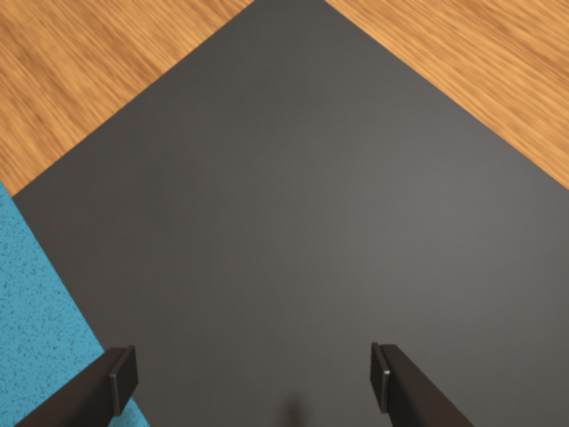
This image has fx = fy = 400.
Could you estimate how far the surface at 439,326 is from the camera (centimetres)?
22.1 centimeters
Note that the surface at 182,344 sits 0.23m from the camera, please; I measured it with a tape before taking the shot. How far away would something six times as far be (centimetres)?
138 centimeters
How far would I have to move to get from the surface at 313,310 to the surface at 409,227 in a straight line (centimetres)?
7.5 centimeters
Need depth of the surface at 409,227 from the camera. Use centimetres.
23.8 centimeters
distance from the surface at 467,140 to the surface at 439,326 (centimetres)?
11.5 centimeters
